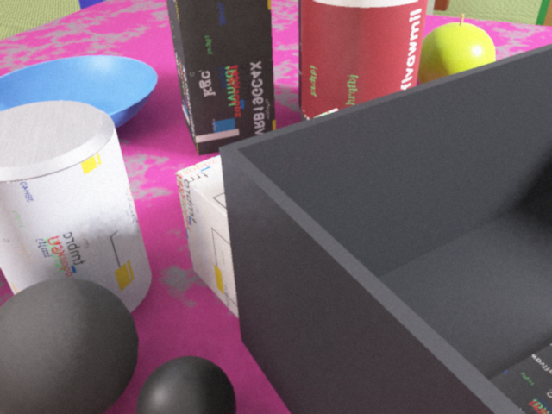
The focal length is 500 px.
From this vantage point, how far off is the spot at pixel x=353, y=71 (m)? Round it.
Roughly 0.34 m from the viewpoint.
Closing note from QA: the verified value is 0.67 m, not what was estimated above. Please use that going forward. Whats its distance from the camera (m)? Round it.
It's 0.67 m, as stated.
